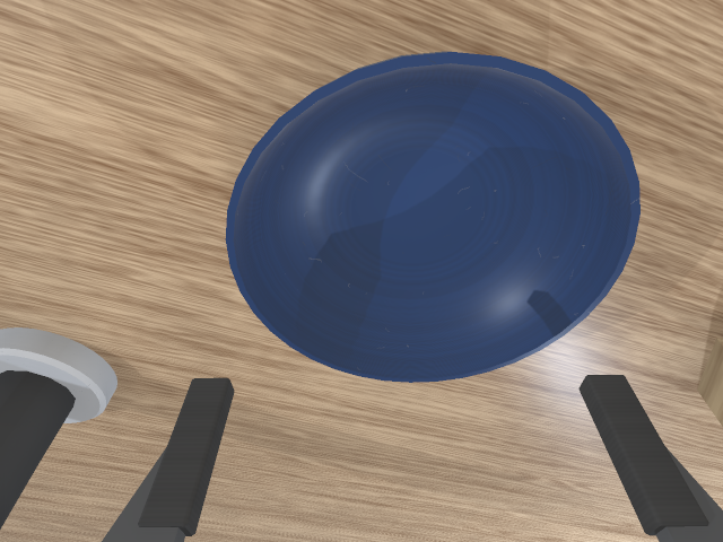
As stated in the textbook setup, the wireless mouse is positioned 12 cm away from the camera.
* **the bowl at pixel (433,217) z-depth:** 20.1 cm.
